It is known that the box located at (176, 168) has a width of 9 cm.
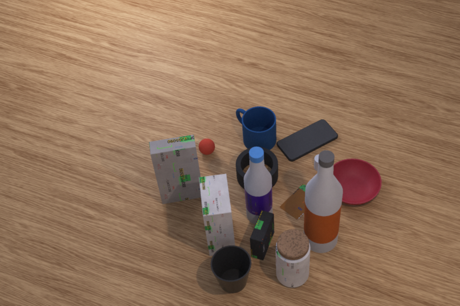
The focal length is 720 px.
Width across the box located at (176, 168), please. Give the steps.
Physical size = 9.0 cm, as given
No estimate is needed, so the answer is 9.0 cm.
